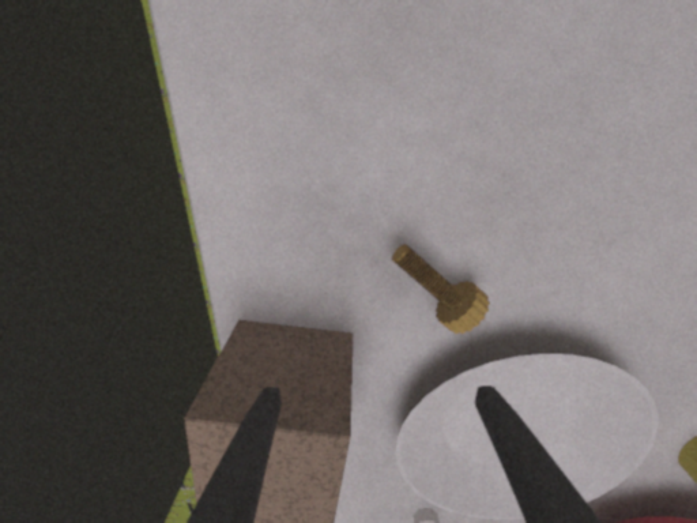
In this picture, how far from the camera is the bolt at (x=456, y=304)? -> approx. 179 mm
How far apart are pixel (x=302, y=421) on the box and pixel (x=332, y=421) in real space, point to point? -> approx. 14 mm
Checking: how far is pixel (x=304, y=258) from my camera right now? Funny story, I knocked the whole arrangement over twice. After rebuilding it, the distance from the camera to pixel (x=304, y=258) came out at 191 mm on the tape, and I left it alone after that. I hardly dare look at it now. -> 191 mm
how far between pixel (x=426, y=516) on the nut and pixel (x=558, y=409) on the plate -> approx. 155 mm
